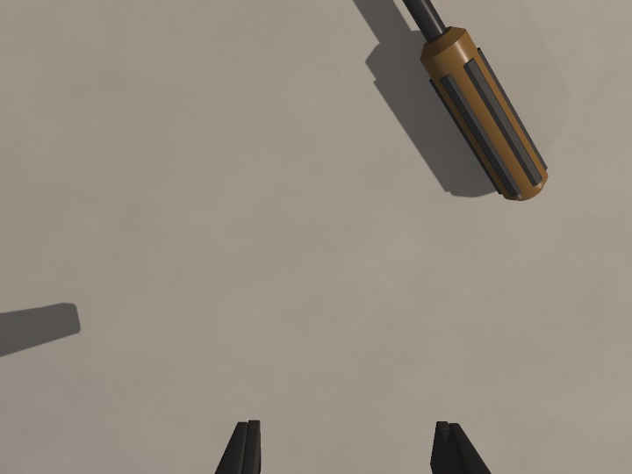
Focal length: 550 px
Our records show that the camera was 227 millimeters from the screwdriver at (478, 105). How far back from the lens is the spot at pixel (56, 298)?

292 millimeters

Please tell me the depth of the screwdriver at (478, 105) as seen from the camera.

227 millimeters

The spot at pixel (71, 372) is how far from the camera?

313 millimeters

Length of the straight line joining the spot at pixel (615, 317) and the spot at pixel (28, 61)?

319 millimeters

